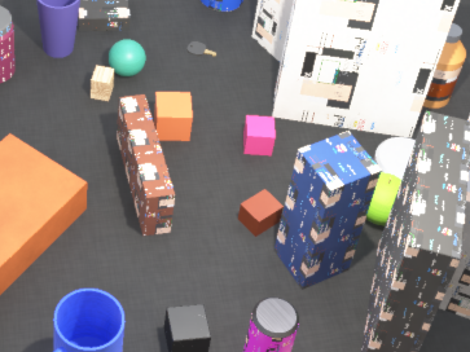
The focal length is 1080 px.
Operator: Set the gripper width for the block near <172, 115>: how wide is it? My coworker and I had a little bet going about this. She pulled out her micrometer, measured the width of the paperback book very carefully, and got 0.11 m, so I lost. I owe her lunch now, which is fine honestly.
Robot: 0.05 m
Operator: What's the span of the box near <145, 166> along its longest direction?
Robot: 0.2 m
